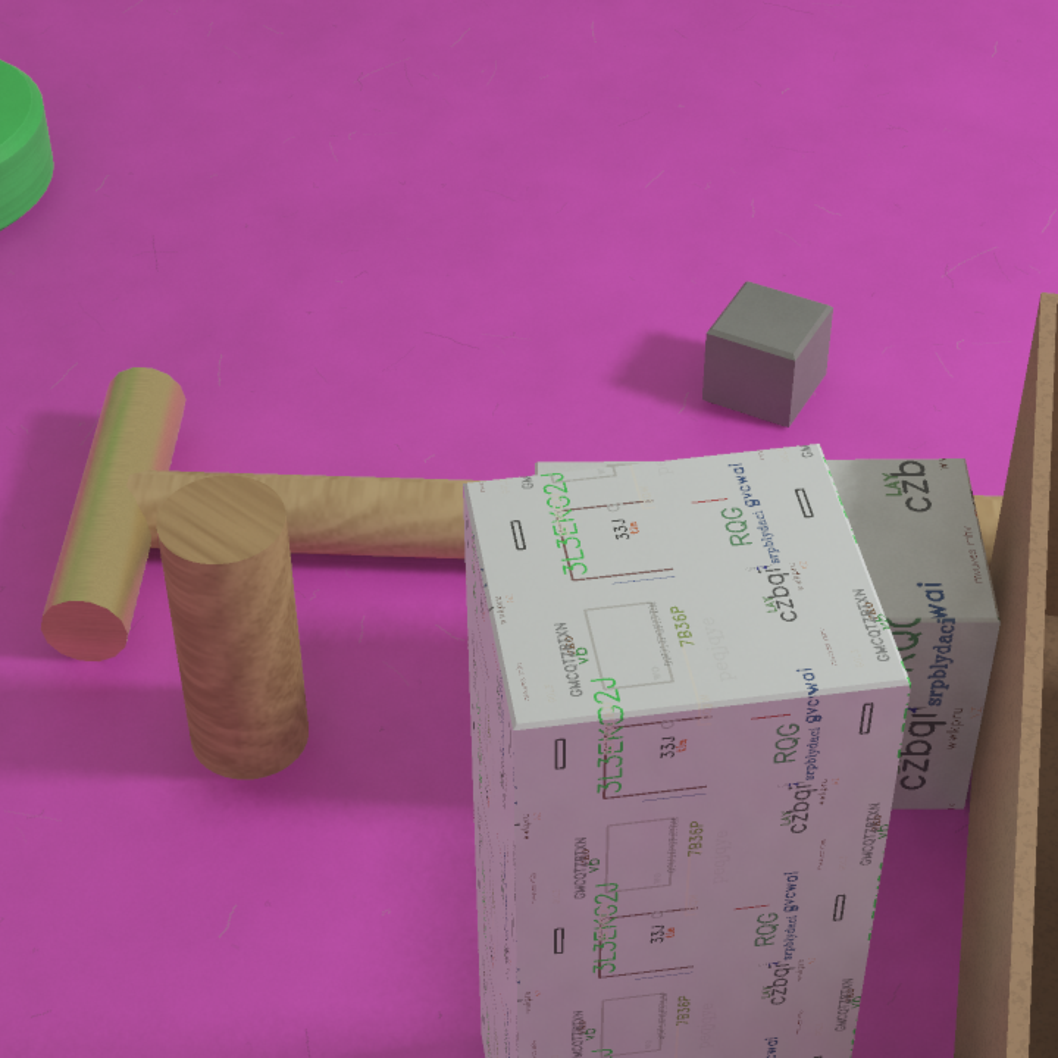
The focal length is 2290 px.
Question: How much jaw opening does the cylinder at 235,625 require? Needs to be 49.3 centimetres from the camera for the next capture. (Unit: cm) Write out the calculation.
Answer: Depth: about 63.2 cm
Endpoints: (174, 637), (295, 617)
Span in the image = sqrt((295 - 174)^2 + (637 - 617)^2) = 123 px
Real span = depth * span in the image / focal length = 63.2 * 123 / 2290 = 3.4 cm
